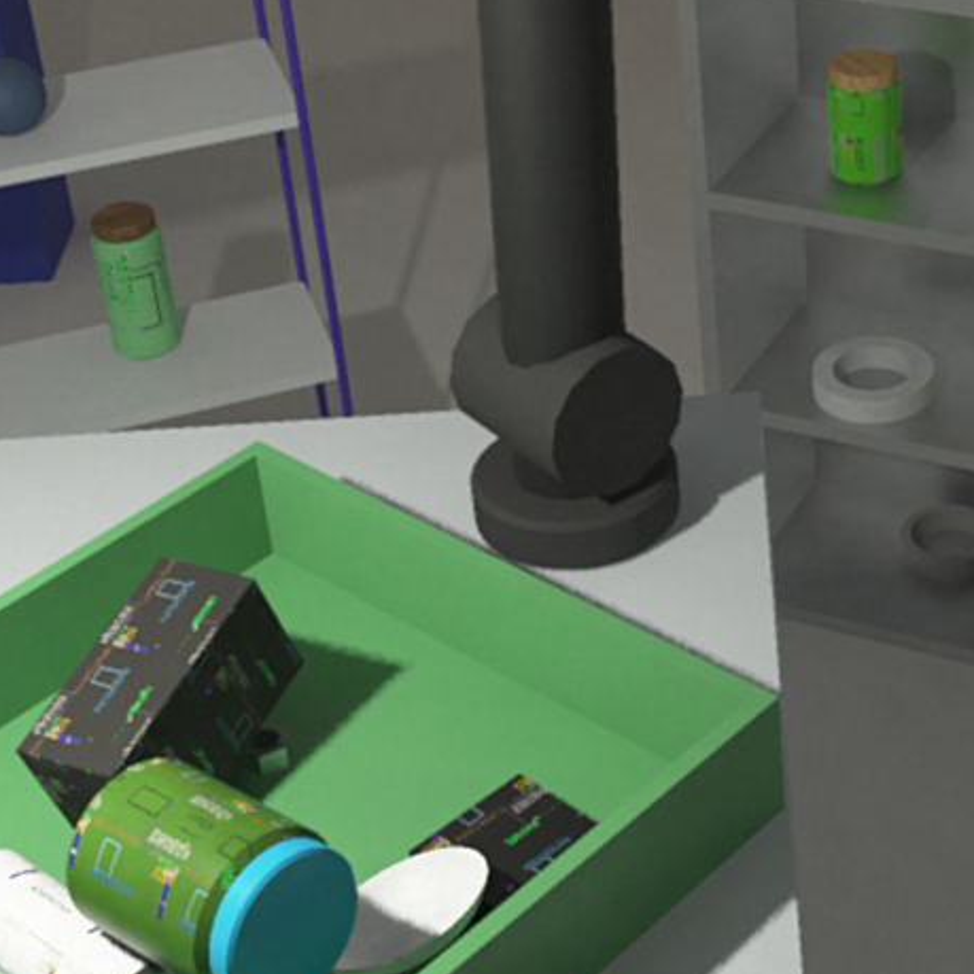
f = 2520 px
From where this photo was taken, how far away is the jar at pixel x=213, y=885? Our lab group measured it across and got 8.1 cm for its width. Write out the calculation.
True size = 8.1 cm (your figure)
Edges: (166, 968), (257, 802)
Apparent size = sqrt((257 - 166)**2 + (968 - 802)**2) = 189 px
Distance = focal length * true size / apparent size = 2520 * 8.1 / 189 = 108.0 cm
